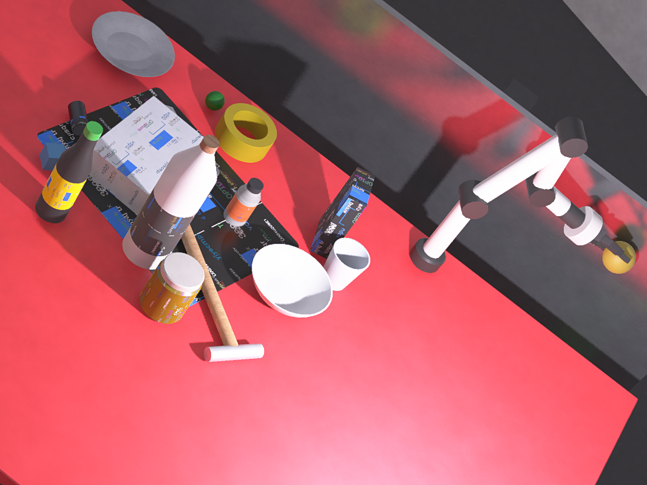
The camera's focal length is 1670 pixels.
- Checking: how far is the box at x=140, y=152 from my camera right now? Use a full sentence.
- The camera is separated from the box at x=140, y=152 by 3.13 m.
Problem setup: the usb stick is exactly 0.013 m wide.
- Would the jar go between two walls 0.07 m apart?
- nope
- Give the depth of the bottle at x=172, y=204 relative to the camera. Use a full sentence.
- In camera coordinates, the bottle at x=172, y=204 has a depth of 2.91 m.
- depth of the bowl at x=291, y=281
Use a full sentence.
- Measured from the camera, the bowl at x=291, y=281 is 3.17 m away.
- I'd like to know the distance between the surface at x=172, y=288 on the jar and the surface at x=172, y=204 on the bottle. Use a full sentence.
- The segment joining the surface at x=172, y=288 on the jar and the surface at x=172, y=204 on the bottle has a length of 0.15 m.
